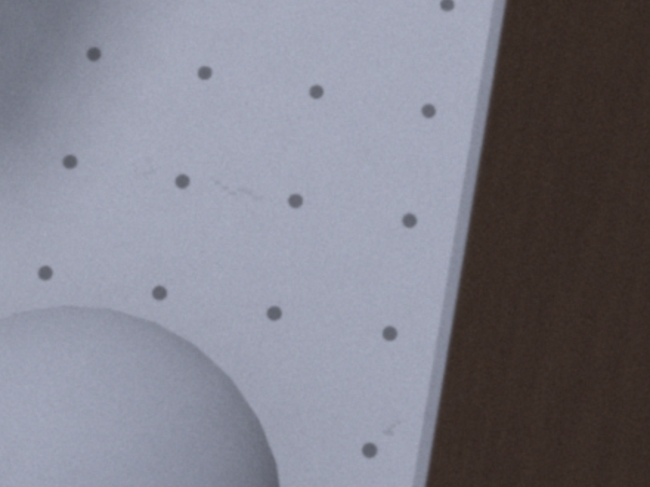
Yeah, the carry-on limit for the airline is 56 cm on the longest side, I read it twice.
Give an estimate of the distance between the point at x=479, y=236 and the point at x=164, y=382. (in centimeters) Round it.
97 cm
